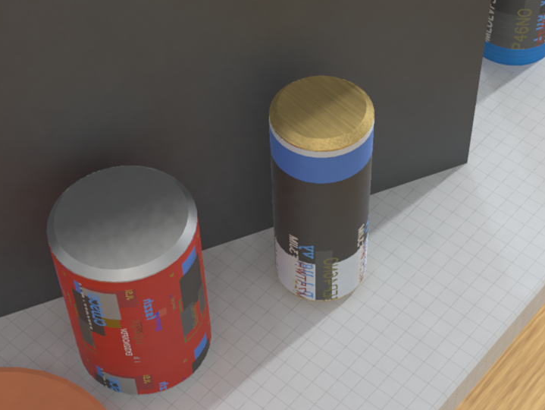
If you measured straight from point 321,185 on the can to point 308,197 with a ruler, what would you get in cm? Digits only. 1.2
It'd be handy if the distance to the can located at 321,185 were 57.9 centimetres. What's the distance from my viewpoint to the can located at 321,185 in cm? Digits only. 57.7
